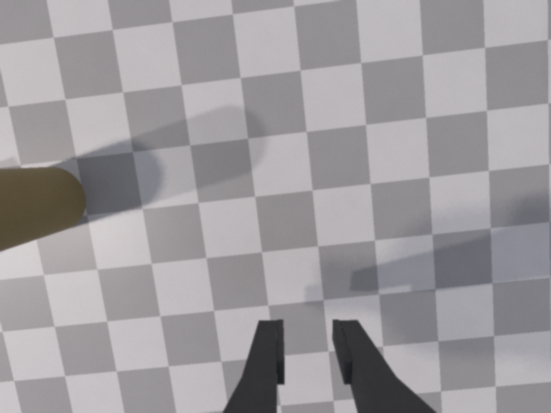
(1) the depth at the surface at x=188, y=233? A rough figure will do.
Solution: About 6 inches.
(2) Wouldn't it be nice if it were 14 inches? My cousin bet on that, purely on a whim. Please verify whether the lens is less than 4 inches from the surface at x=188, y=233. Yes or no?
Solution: No.
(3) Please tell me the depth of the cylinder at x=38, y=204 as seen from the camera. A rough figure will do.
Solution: About 5 inches.
